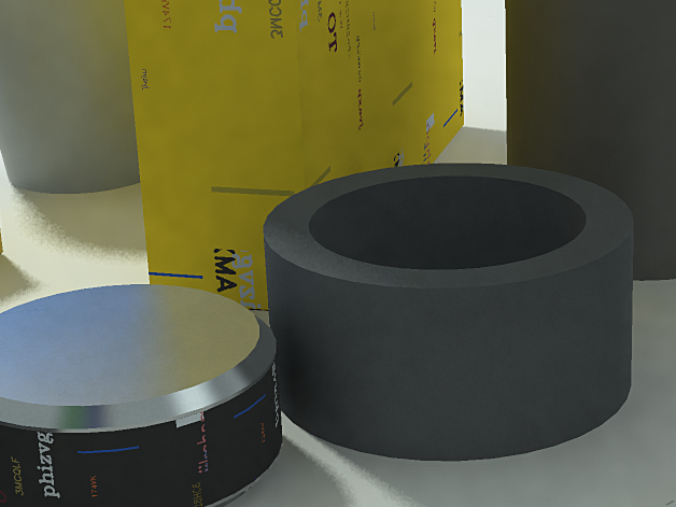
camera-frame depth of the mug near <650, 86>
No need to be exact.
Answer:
Around 21 inches
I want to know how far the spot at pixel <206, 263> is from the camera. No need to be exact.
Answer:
Around 22 inches
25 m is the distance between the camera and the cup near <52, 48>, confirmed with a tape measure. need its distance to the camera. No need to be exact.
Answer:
About 25 inches, going by the photo. Is 25 m a typo?
